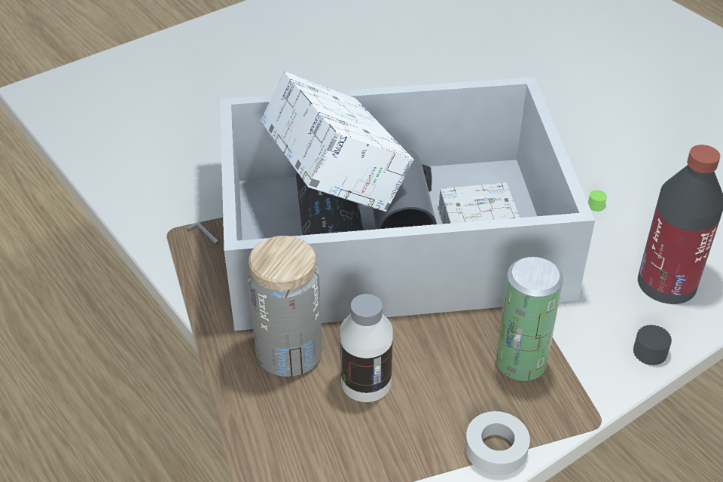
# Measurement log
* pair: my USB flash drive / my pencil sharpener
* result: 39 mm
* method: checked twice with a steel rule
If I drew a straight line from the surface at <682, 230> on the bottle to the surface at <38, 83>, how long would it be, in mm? About 902 mm.
